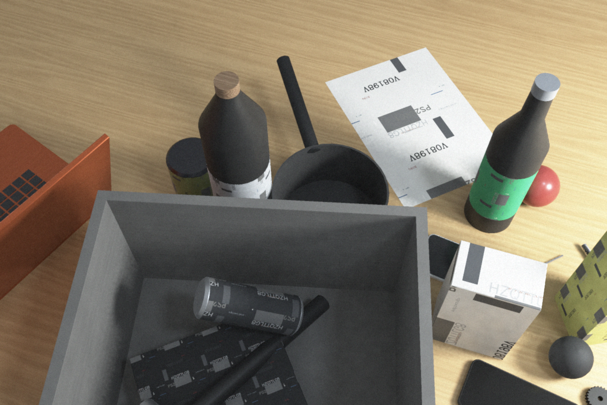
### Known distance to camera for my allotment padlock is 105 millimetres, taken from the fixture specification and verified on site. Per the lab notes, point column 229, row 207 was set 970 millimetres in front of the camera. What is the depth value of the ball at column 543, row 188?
1221 millimetres

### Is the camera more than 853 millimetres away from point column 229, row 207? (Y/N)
Y

